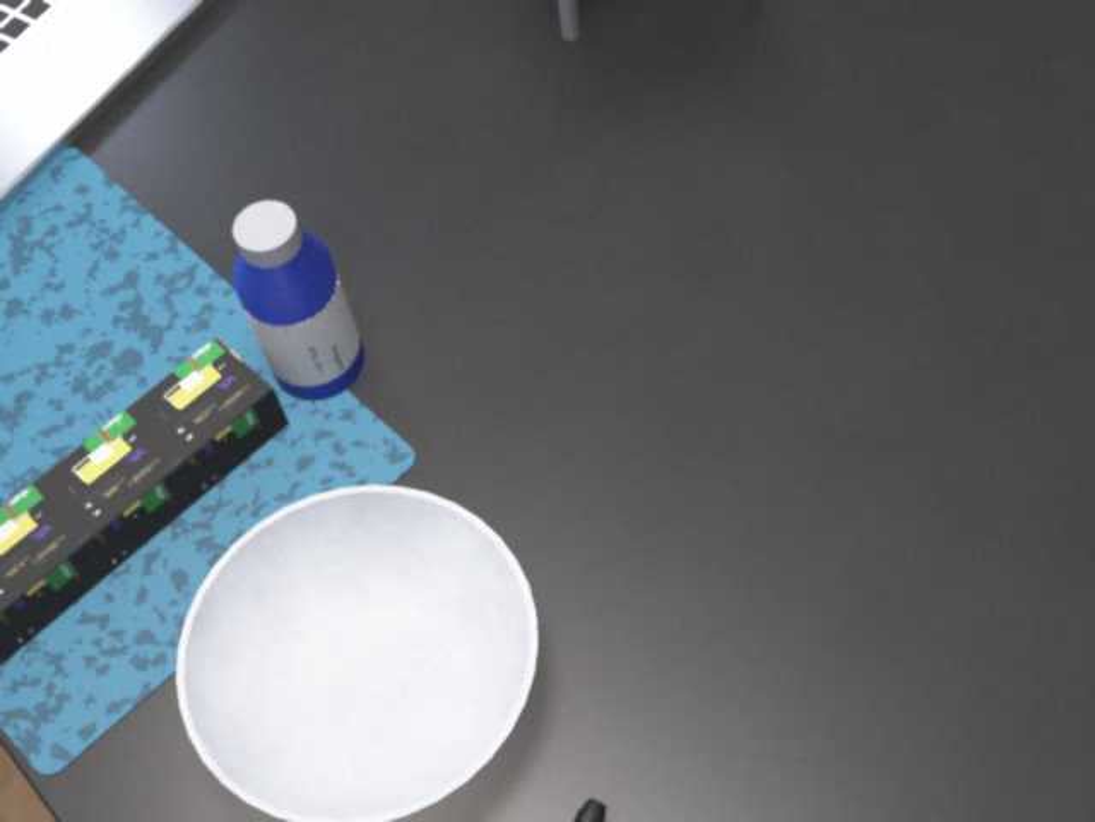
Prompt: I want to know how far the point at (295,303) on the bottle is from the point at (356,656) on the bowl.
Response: 171 mm

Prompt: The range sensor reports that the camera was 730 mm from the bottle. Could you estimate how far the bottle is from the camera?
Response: 730 mm

